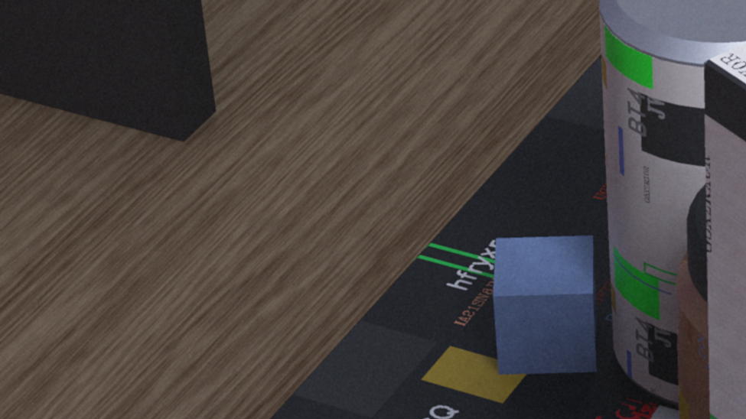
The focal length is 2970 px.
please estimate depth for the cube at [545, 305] 32.9 inches
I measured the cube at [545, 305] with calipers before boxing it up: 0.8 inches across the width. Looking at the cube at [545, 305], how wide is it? 0.8 inches
